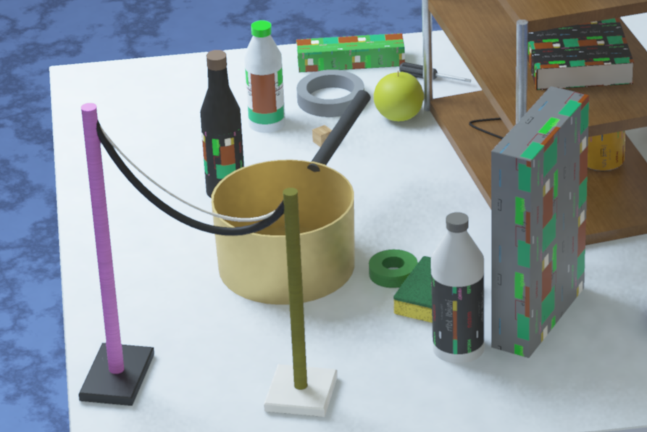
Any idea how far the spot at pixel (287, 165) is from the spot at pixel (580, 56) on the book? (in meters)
Roughly 0.44 meters in a straight line.

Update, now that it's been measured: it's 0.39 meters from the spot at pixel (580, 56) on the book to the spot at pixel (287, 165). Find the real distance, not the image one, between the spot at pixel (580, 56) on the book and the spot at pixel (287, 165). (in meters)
0.39 meters, as you mentioned.

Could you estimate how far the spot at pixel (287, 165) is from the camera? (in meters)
3.04 meters.

